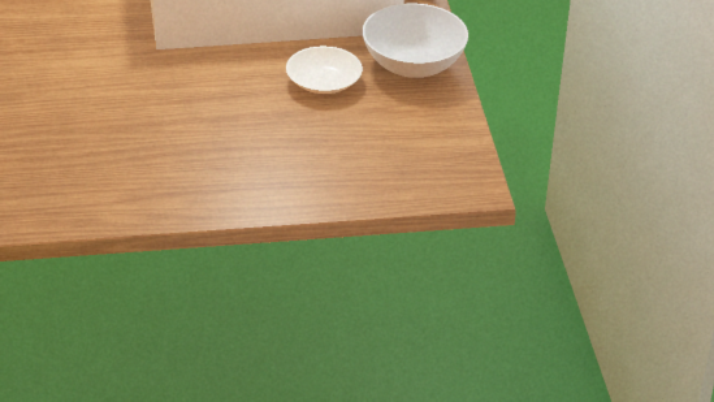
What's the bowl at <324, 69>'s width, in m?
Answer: It measures about 0.12 m.
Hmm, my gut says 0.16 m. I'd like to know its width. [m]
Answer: 0.12 m
